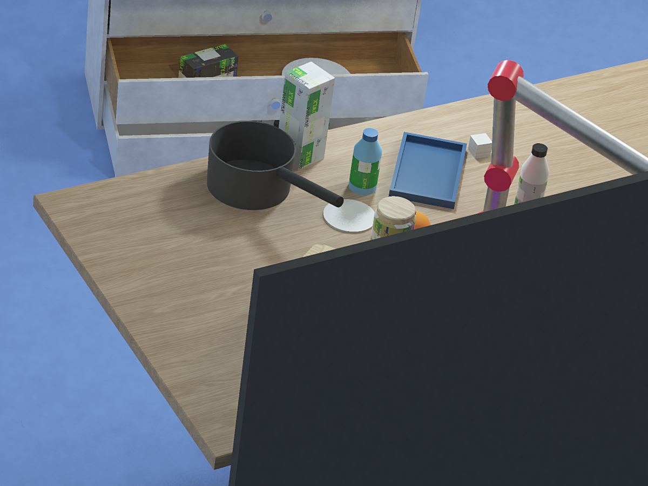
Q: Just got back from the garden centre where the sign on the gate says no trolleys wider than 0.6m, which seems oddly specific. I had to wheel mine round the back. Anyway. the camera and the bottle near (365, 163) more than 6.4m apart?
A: no
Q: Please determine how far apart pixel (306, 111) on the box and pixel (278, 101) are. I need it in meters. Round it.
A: 1.3
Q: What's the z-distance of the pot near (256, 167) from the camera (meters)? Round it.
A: 4.4
